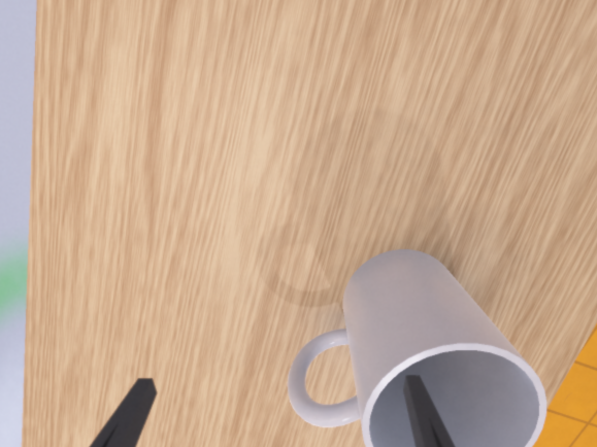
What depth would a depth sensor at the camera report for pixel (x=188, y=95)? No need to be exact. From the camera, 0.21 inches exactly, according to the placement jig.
About 9 inches, going by the photo. Is 0.21 inches a typo?
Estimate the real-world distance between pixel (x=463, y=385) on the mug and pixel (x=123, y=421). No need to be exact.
7 inches
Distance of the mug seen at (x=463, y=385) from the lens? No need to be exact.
8 inches
